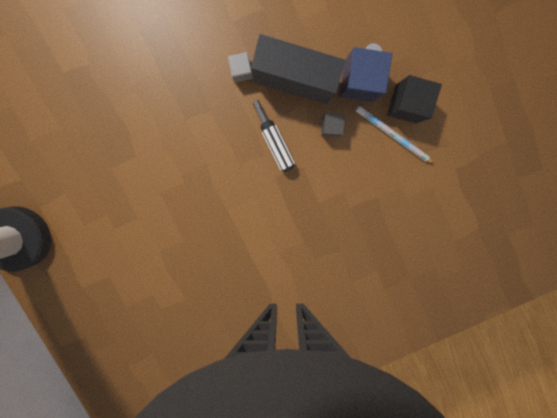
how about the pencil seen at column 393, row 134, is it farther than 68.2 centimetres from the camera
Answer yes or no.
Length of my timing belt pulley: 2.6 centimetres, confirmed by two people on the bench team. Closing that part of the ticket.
no
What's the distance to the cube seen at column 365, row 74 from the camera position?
about 36.6 centimetres
